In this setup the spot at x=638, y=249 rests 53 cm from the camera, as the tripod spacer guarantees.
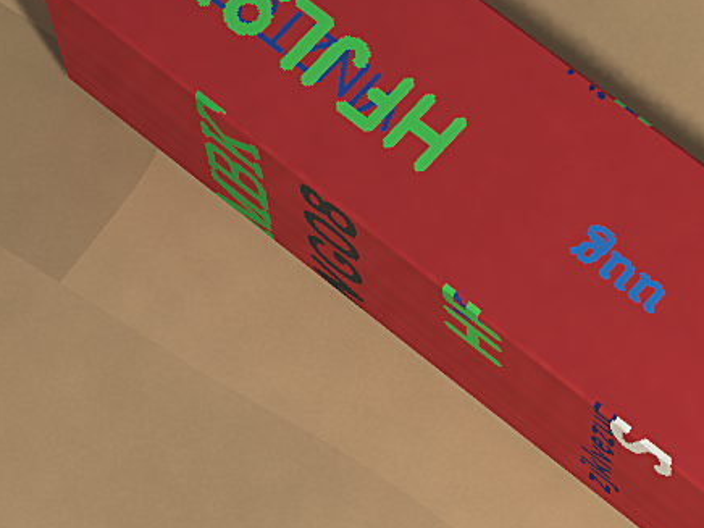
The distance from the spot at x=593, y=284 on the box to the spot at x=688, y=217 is 2.1 cm.
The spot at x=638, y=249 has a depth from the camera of 53 cm.
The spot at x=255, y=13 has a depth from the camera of 55.1 cm.
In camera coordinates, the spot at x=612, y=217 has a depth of 53.3 cm.
